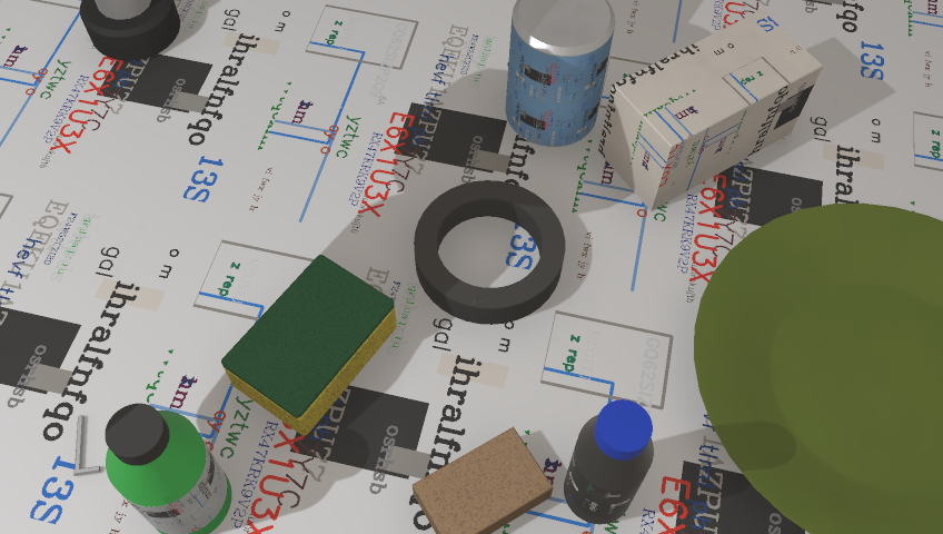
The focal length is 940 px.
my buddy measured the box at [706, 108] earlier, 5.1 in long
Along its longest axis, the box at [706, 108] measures 5.1 in.
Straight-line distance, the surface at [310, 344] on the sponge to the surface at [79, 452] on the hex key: 5.1 in.
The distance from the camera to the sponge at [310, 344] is 18.9 in.
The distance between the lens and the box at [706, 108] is 20.6 in.
